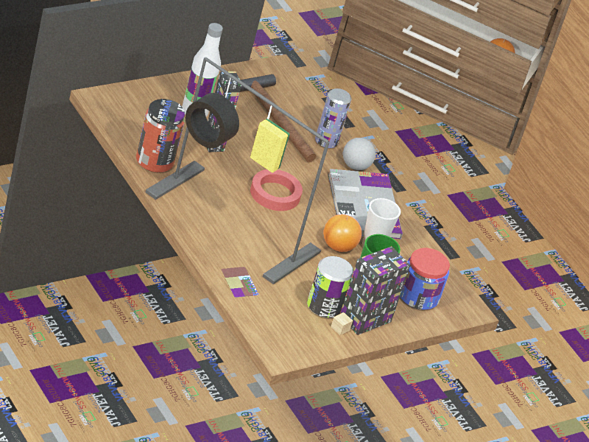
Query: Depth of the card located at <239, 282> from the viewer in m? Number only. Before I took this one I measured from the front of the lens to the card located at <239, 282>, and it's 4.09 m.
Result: 4.09
